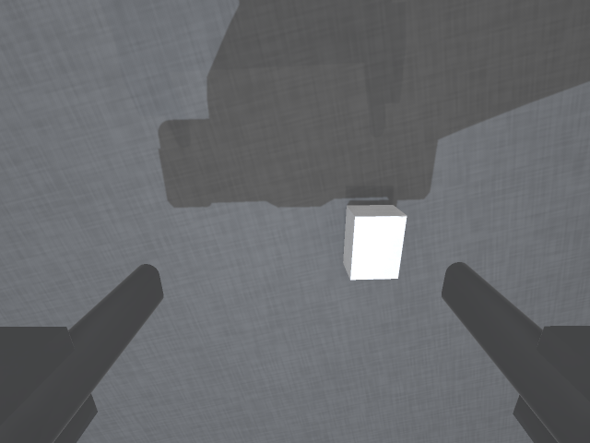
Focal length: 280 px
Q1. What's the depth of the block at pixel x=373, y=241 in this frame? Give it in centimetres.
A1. roughly 17.6 centimeters

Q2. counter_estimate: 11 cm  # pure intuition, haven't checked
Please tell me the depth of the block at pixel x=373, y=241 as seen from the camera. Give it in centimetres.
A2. roughly 17.6 centimeters

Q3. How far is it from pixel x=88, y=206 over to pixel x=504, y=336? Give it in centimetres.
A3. roughly 22.7 centimeters

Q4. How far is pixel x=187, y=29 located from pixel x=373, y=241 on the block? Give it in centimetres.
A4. roughly 16.4 centimeters

